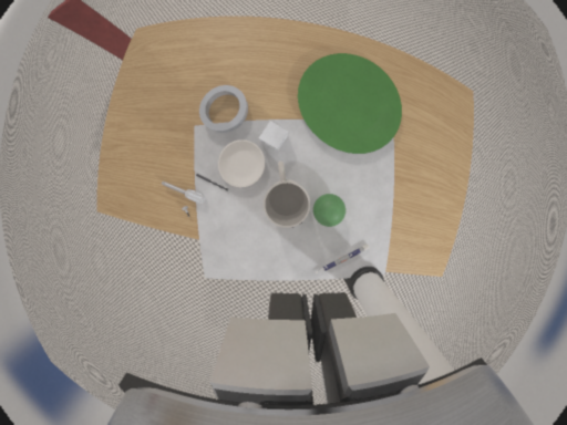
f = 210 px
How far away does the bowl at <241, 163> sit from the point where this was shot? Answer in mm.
Roughly 433 mm.
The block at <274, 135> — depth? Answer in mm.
387 mm, roughly.
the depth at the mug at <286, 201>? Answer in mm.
The camera is 447 mm from the mug at <286, 201>.
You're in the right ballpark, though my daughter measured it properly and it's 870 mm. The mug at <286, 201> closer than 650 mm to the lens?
No
